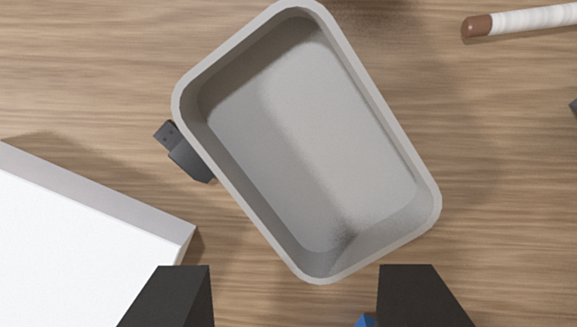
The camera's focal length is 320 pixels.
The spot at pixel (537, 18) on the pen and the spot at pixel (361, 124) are 8.6 cm apart.
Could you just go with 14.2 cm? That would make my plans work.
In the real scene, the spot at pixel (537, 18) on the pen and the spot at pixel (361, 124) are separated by 8.6 cm, point to point.
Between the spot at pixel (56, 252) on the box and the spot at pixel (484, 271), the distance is 23.5 cm.
